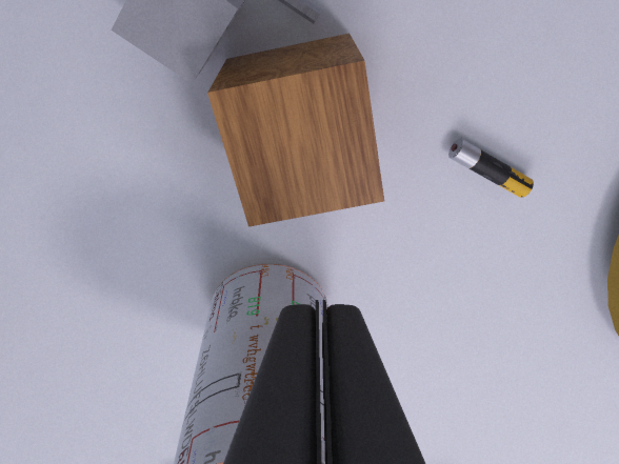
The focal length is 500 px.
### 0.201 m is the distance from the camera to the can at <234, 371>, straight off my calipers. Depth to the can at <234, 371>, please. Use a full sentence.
The can at <234, 371> sits 0.201 m from the camera.

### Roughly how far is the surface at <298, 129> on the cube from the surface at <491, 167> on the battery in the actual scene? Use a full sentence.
Taking depth into account, the surface at <298, 129> on the cube and the surface at <491, 167> on the battery are 0.106 m apart.

